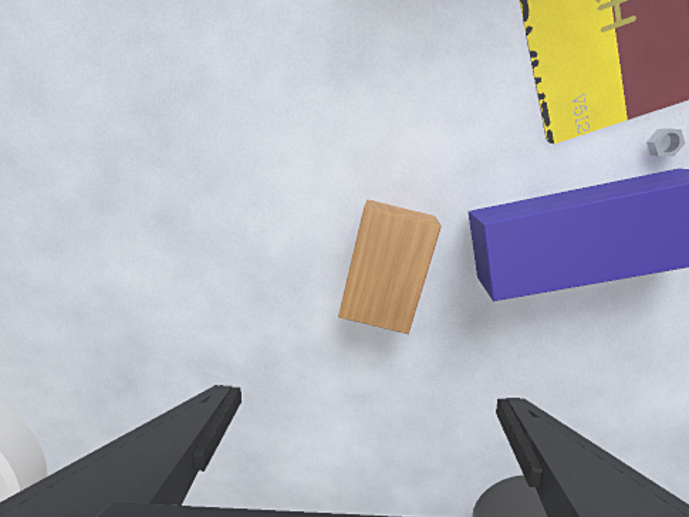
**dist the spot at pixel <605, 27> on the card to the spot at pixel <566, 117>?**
Straight line: 3.1 centimetres.

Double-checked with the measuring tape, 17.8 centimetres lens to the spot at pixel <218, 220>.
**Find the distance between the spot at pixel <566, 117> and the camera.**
15.2 centimetres.

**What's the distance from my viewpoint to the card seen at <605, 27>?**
Depth: 14.3 centimetres.

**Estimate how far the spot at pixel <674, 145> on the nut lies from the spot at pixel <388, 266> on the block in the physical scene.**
I get 11.6 centimetres.

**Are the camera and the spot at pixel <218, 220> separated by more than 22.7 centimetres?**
no

